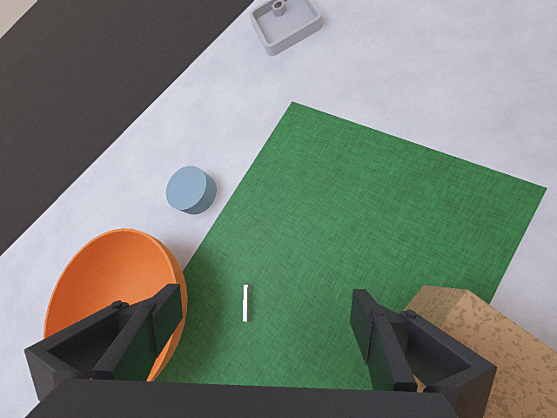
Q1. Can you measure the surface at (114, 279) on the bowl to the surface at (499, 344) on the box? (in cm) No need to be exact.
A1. roughly 36 cm

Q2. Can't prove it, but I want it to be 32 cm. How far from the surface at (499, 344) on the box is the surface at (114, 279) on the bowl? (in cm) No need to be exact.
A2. roughly 36 cm

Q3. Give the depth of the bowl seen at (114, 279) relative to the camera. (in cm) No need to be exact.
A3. roughly 29 cm

